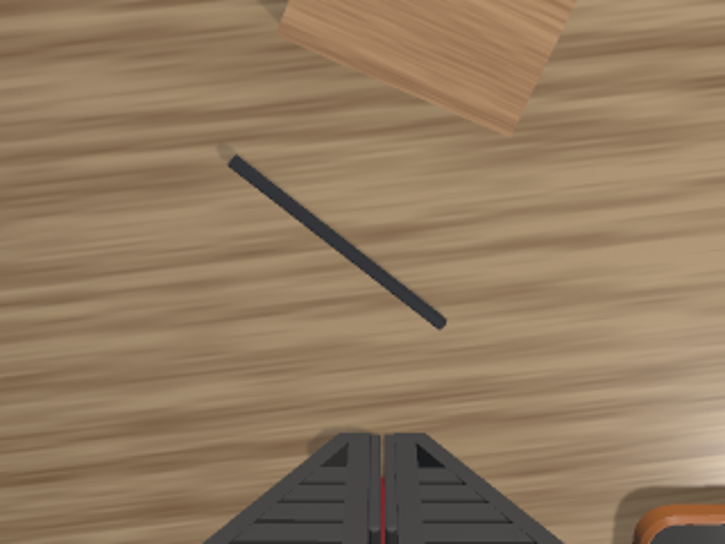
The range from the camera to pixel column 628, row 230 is 8.5 in.
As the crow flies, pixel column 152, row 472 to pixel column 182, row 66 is 4.7 in.
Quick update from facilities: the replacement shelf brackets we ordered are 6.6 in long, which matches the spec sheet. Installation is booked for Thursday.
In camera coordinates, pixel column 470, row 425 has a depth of 9.2 in.
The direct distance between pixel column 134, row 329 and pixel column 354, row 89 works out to 3.6 in.
